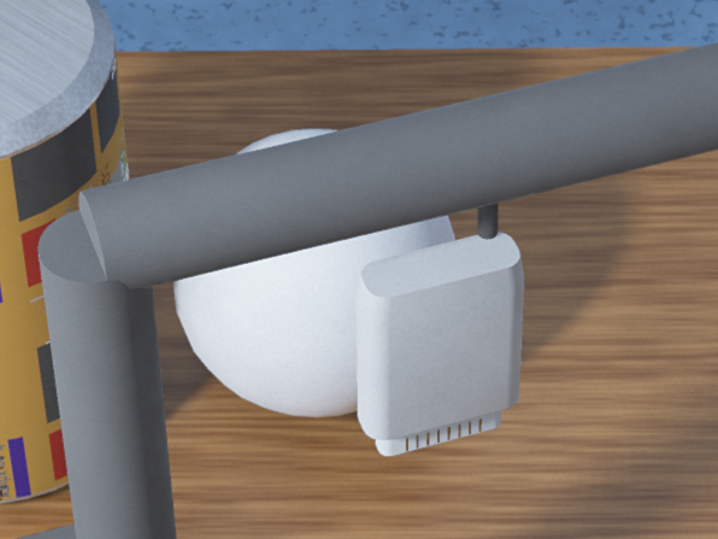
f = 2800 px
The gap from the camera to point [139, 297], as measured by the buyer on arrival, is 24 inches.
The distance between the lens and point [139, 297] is 24 inches.
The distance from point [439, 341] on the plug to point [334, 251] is 7 inches.
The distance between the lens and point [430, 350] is 25 inches.
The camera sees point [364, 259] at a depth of 32 inches.
